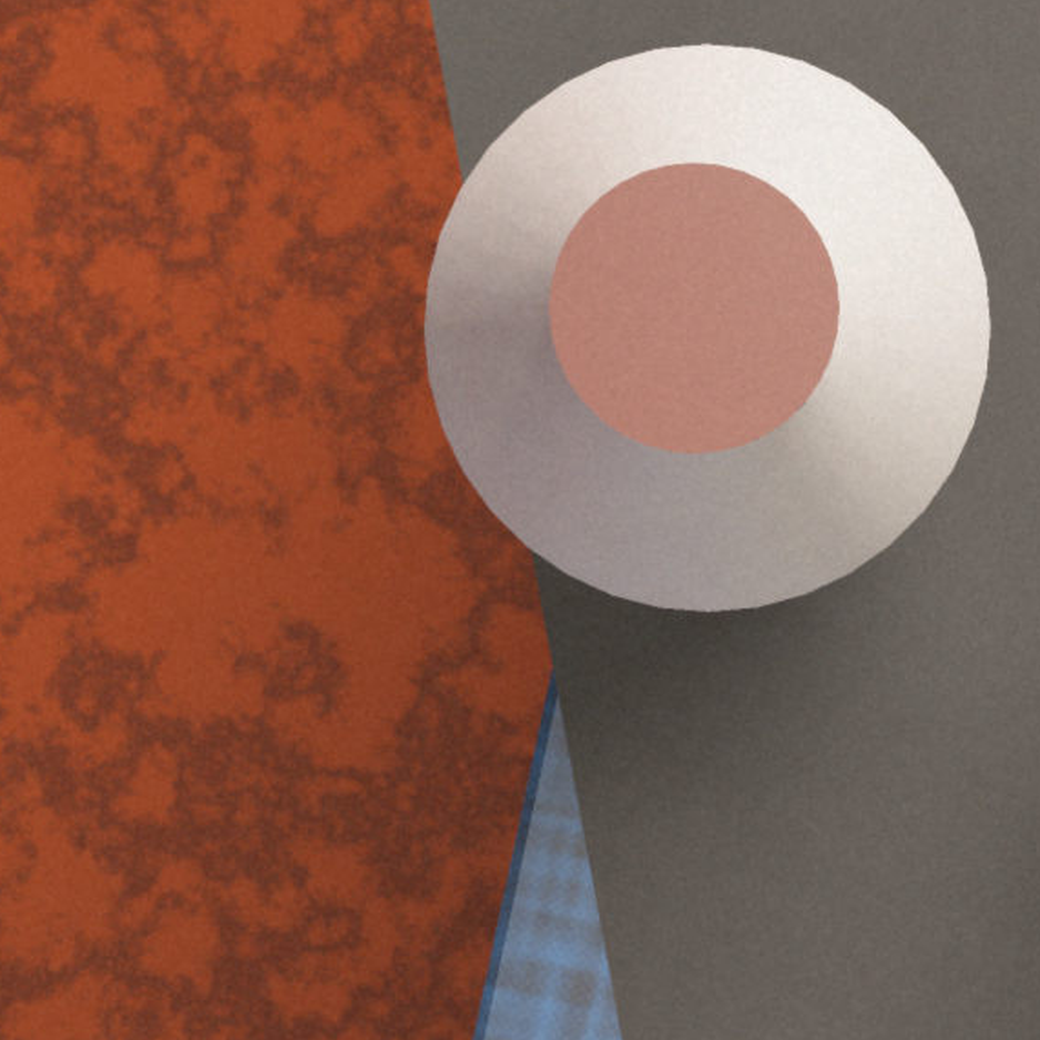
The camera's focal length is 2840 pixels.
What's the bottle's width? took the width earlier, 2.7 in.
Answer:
2.7 in.
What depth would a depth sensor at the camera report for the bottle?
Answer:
11.5 in.
